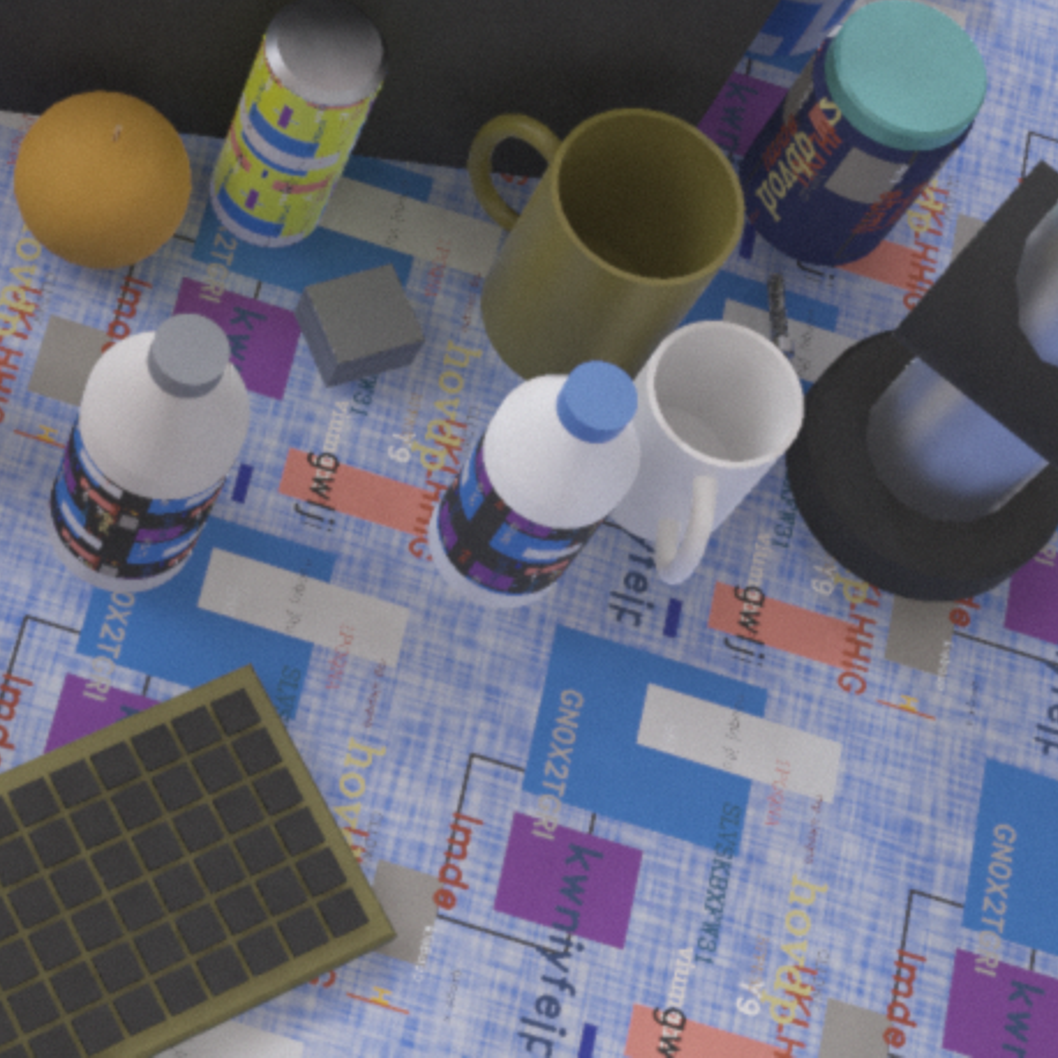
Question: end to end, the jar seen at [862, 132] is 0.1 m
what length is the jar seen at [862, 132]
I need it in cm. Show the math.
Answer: Real size = 10.0 cm (your figure)
Answer: 10.0 cm
